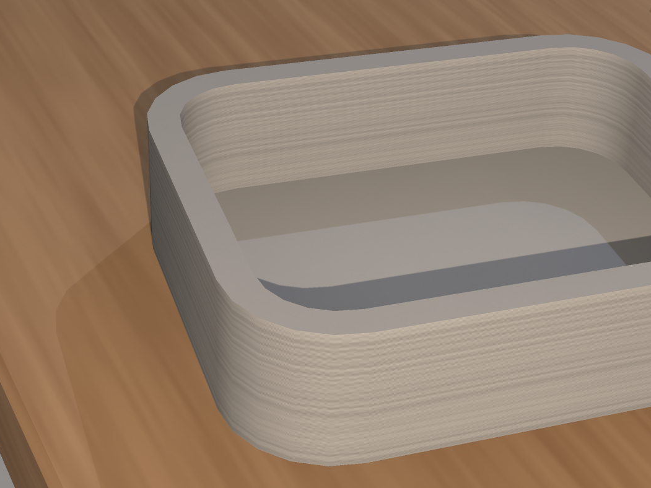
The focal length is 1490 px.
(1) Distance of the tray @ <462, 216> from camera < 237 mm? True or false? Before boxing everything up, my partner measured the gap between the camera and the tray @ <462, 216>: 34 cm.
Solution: false
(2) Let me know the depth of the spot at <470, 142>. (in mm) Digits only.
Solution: 360
